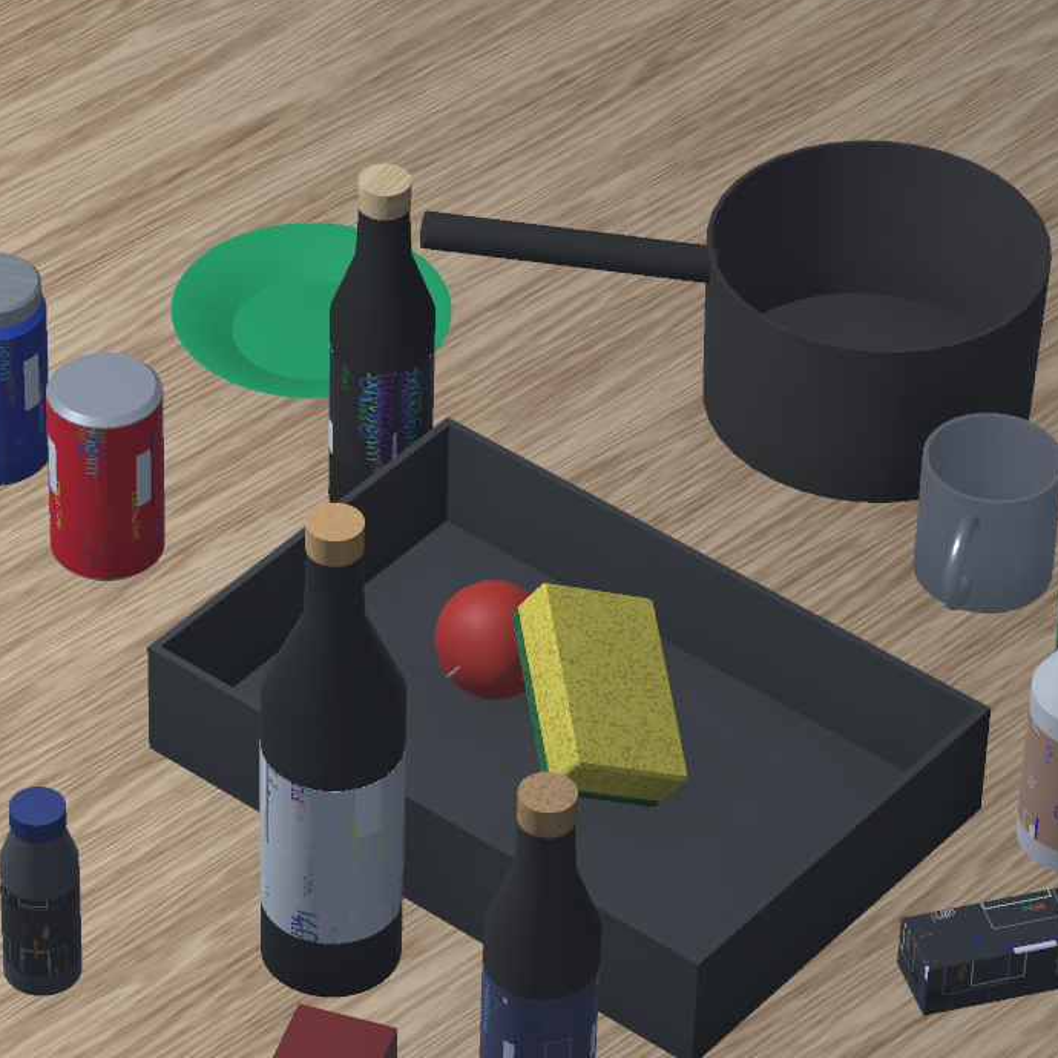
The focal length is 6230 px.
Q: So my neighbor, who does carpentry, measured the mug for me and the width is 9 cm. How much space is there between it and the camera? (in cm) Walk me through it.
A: True size ~ 9.0 cm (given)
Opposite edges: (918, 505), (1057, 520)
Apparent size = sqrt((1057 - 918)**2 + (520 - 505)**2) = 140 px
Depth = focal length * true size / apparent size = 6230 * 9.0 / 140 = 400.5 cm
